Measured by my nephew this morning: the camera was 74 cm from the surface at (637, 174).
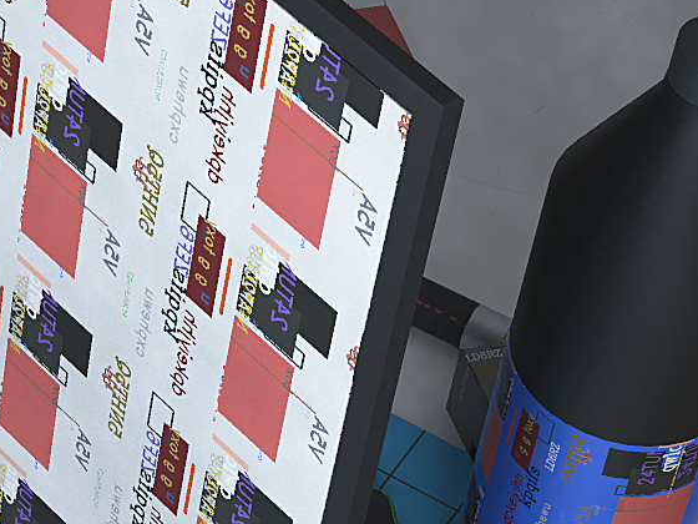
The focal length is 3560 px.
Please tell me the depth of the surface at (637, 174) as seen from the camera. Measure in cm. 74 cm.
